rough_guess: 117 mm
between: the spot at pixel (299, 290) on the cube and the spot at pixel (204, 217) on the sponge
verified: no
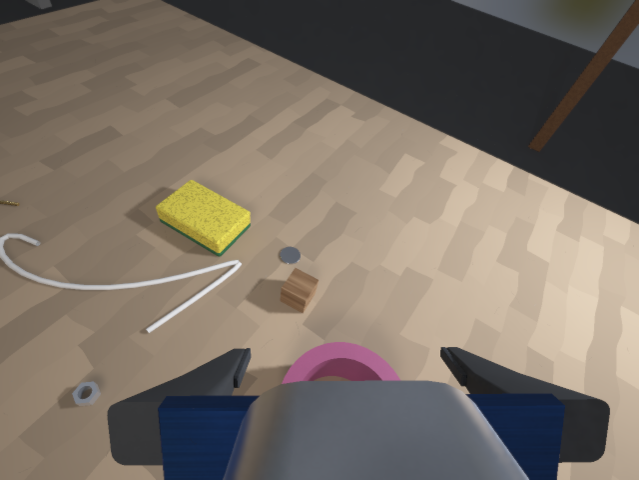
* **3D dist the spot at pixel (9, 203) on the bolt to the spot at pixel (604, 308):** 691 mm
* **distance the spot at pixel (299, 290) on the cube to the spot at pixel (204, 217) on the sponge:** 135 mm
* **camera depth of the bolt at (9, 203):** 387 mm
